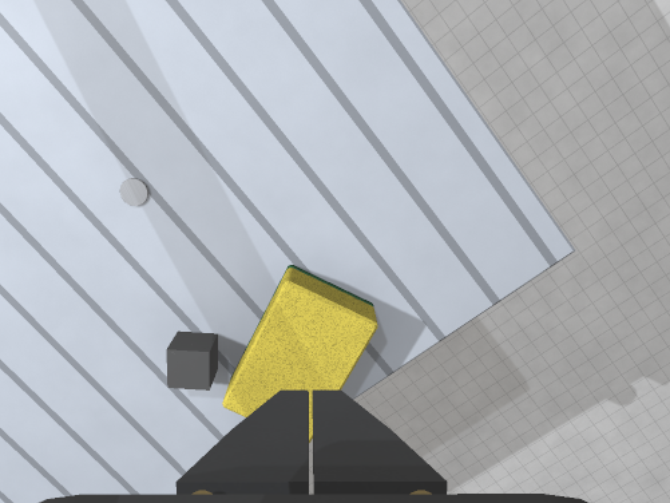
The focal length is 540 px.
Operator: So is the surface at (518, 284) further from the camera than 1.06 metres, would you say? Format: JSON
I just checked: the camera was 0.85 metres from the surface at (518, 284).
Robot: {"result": false}
